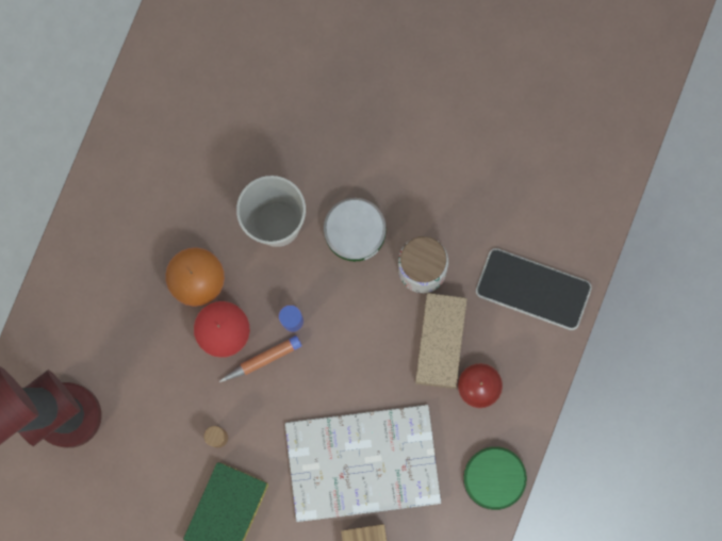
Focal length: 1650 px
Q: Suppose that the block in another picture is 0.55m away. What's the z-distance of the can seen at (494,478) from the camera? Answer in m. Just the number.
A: 2.2
